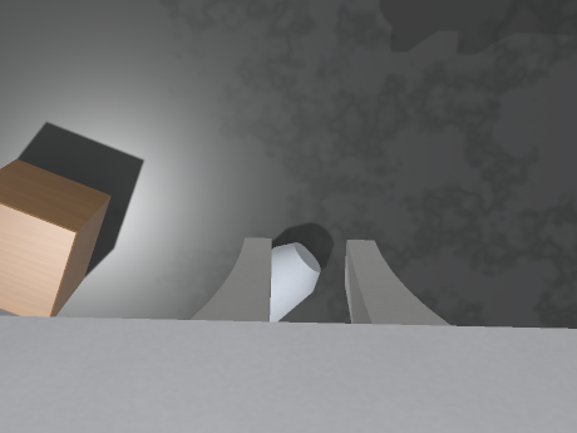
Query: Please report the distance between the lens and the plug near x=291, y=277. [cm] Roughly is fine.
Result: 23 cm
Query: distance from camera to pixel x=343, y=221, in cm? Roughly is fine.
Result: 24 cm
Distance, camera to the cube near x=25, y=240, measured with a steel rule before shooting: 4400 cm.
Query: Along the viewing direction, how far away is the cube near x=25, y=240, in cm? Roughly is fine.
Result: About 21 cm, going by the photo. Is 4400 cm a typo?
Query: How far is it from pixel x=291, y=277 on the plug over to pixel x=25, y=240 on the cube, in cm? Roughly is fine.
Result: 9 cm
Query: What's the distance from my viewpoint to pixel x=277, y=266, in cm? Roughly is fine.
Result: 23 cm
